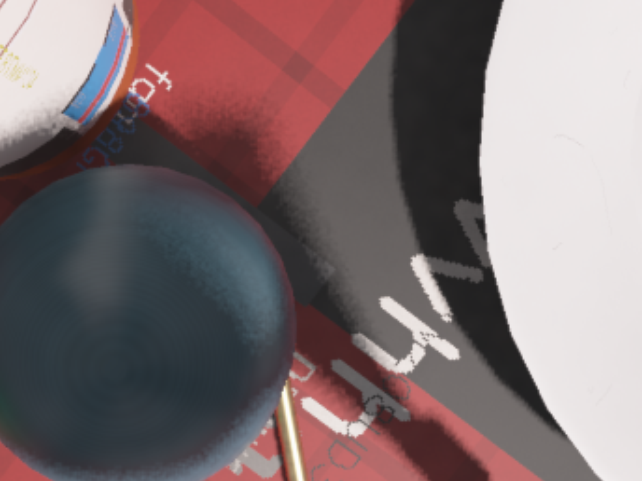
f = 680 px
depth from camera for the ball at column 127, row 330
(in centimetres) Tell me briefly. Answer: Depth: 8.8 cm.
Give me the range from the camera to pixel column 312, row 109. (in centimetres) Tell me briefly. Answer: It's about 14.7 cm away.
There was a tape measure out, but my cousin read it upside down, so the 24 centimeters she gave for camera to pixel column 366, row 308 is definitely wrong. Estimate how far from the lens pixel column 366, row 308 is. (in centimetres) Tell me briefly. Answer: It's 15.3 cm away.
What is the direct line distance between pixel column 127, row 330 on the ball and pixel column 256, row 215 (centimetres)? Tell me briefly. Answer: Straight line: 6.2 cm.
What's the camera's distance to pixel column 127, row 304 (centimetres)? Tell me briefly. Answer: Estimated at 8.9 cm.
